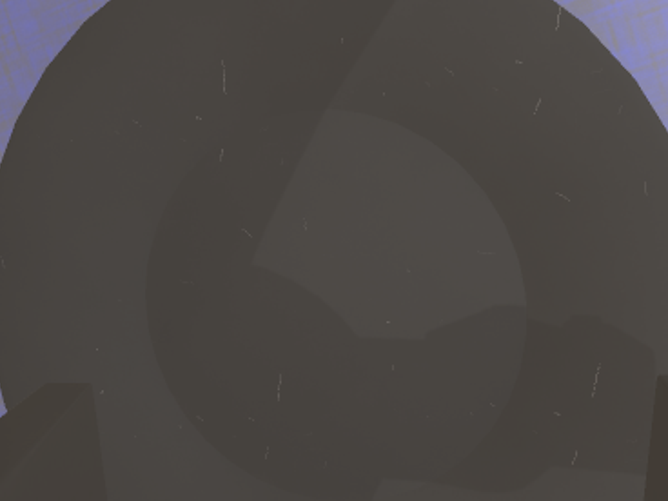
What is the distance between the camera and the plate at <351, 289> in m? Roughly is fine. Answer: 0.17 m
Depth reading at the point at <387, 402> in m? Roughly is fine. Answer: 0.17 m
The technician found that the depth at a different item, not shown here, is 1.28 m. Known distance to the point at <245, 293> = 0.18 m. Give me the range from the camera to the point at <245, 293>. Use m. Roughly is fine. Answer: 0.18 m
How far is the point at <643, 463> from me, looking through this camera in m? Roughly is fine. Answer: 0.14 m
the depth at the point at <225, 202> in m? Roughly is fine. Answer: 0.18 m
